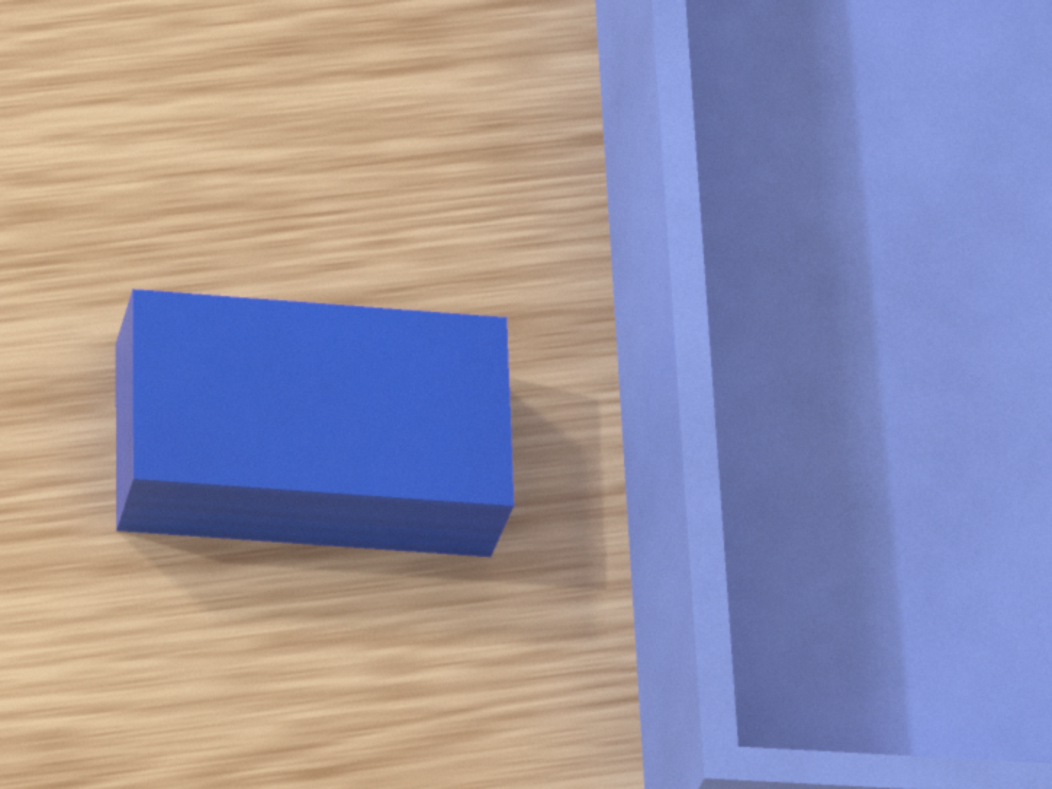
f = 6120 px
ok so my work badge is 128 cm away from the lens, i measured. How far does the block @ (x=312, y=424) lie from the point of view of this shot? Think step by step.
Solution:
Actual size ~ 4.7 cm
Opposite edges: (306, 543), (323, 304)
Size in the image = sqrt((323 - 306)**2 + (543 - 304)**2) = 240 px
Depth = focal length * actual size / size in the image = 6120 * 4.7 / 240 = 119.8 cm
